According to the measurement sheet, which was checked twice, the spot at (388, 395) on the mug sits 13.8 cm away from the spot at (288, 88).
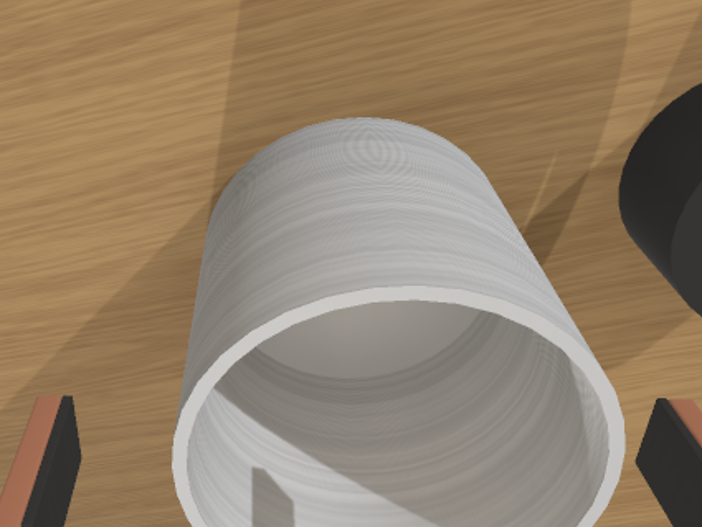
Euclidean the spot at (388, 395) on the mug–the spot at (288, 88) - 13.8 cm
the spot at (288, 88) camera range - 28.1 cm
